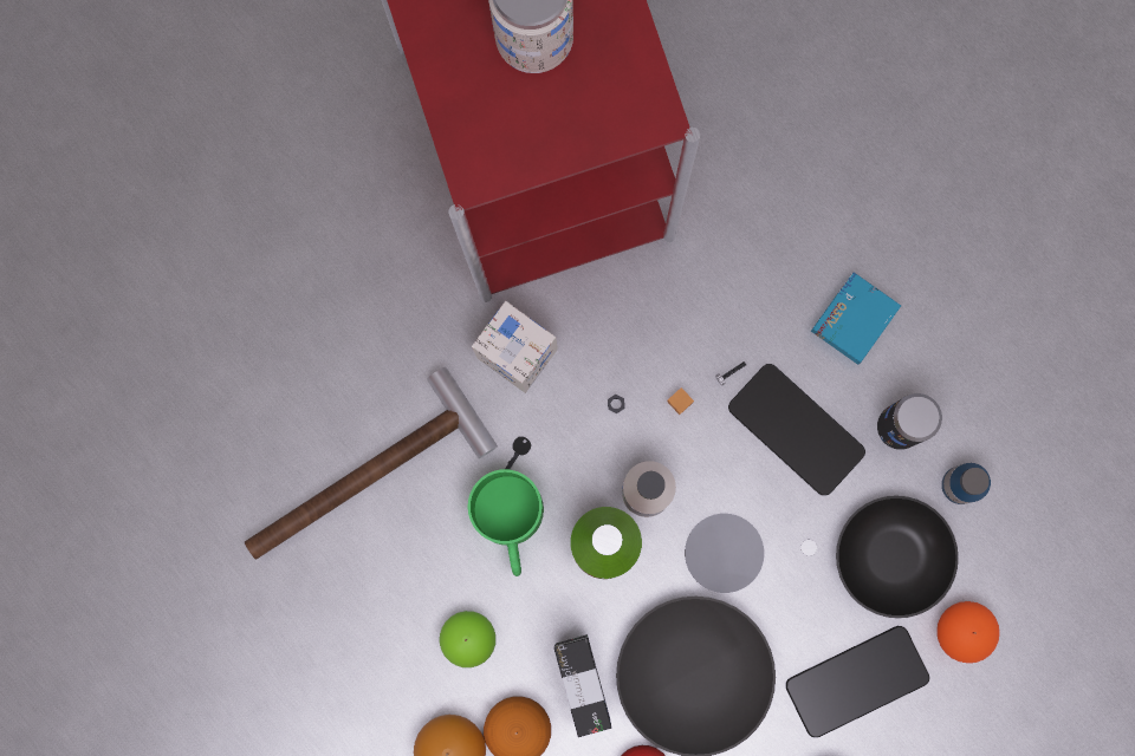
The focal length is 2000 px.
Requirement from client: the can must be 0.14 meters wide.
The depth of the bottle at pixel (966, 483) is 2.22 meters.
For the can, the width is 0.05 meters.
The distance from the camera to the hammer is 2.29 meters.
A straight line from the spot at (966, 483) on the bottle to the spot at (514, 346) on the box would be 0.52 meters long.
